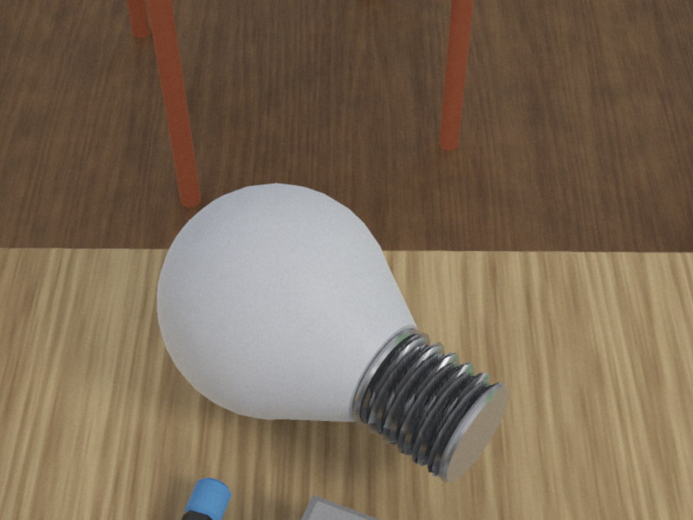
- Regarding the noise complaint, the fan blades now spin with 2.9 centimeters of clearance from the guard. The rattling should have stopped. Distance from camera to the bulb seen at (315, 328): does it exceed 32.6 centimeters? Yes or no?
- No
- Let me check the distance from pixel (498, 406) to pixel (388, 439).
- 2.6 centimeters
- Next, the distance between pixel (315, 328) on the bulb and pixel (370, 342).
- 1.2 centimeters
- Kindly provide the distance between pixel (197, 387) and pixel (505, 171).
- 135 centimeters
